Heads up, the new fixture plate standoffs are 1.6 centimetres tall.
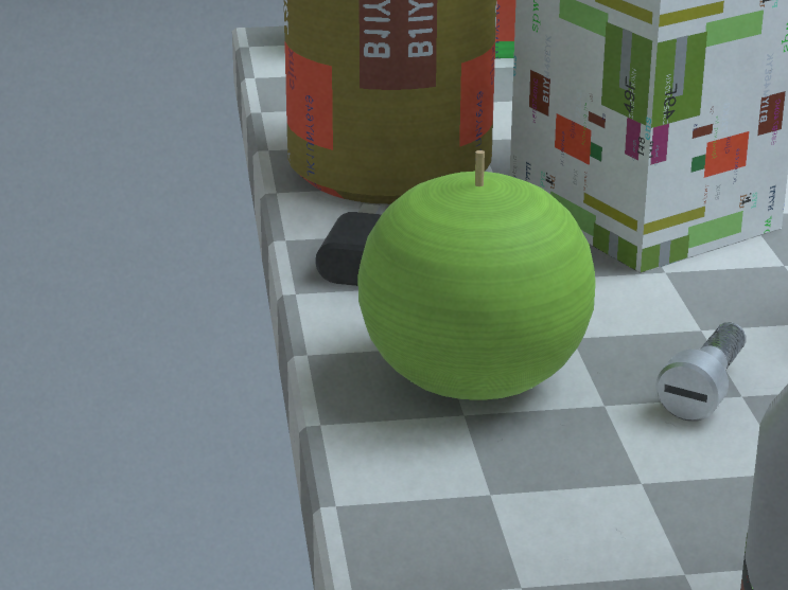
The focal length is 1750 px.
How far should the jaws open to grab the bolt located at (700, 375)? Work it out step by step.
Depth ~ 50.2 cm
Opposite edges: (680, 351), (728, 387)
Size in the image = sqrt((728 - 680)**2 + (387 - 351)**2) = 60 px
Physical size = depth * size in the image / focal length = 50.2 * 60 / 1750 = 1.7 cm
